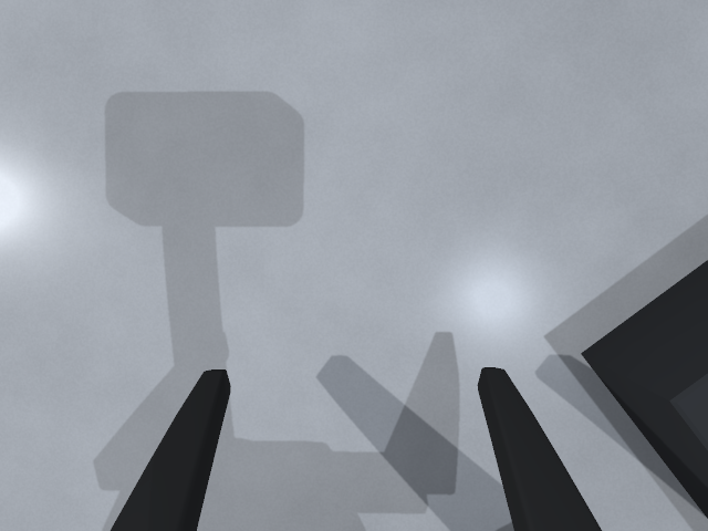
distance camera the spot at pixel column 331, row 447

About 143 millimetres.

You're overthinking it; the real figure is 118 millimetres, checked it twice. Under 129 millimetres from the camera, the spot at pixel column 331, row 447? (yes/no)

Yes.

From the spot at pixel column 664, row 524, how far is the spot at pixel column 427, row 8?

About 140 millimetres.

